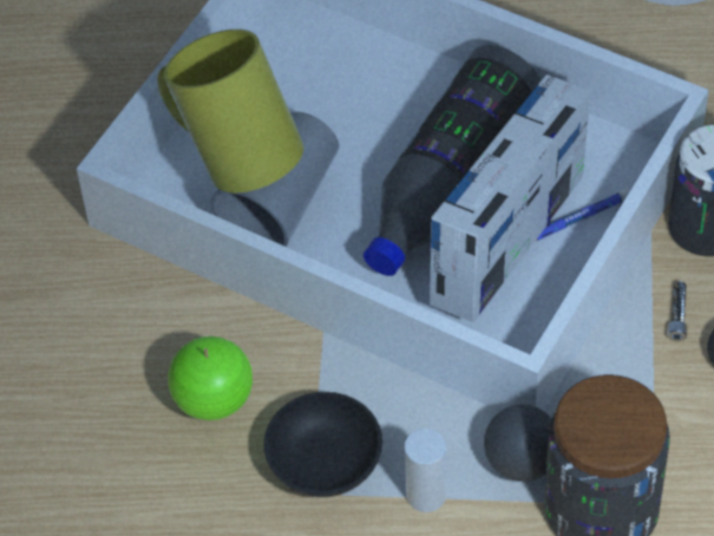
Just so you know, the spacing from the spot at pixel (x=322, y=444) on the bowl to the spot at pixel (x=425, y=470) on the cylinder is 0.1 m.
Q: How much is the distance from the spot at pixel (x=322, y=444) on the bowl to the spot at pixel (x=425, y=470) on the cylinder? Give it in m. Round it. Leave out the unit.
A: 0.1
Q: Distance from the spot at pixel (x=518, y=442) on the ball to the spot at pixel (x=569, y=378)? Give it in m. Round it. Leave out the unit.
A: 0.1
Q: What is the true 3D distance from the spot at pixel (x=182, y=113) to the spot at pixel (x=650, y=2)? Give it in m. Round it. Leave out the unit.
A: 0.4
